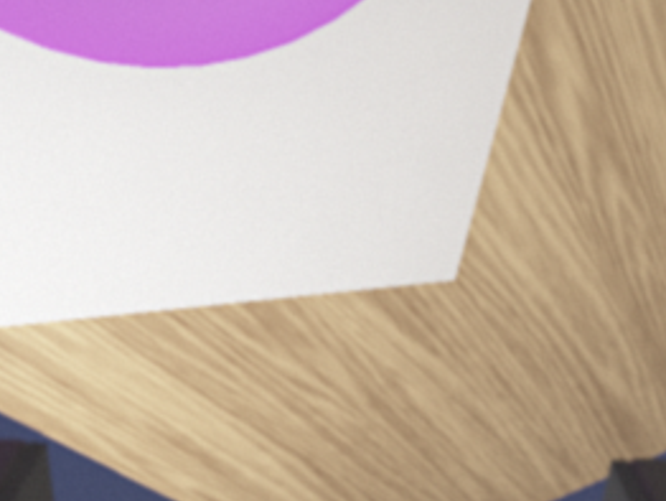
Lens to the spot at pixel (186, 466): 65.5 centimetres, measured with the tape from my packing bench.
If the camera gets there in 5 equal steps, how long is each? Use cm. 13.1 centimetres.
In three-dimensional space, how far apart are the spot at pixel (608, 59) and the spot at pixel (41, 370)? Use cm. 39.3 centimetres.
